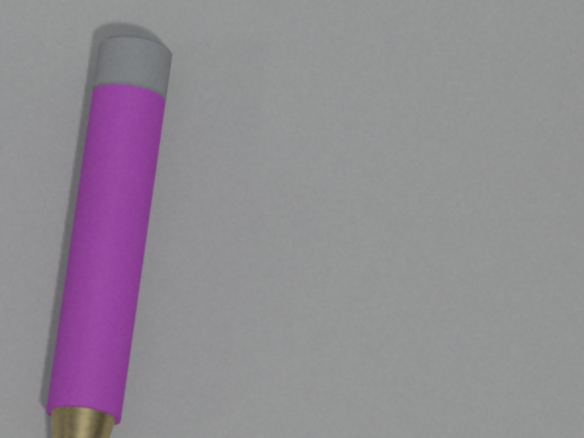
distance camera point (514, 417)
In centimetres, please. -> 113.7 centimetres.
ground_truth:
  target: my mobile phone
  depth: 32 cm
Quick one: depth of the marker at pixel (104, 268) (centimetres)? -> 112.7 centimetres.
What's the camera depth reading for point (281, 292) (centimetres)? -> 114.6 centimetres.
